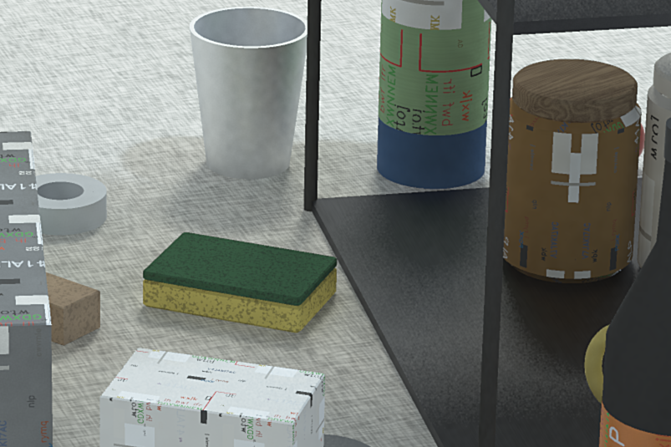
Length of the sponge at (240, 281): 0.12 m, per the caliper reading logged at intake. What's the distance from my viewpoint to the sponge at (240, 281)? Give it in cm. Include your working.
Actual span ≈ 12.0 cm (your figure)
Opposite edges: (148, 266), (330, 297)
Span in pixels = sqrt((330 - 148)^2 + (297 - 266)^2) = 185 px
Focal length ≈ 3420 px
Depth = focal length * actual span / span in pixels = 3420 * 12.0 / 185 = 221.8 cm
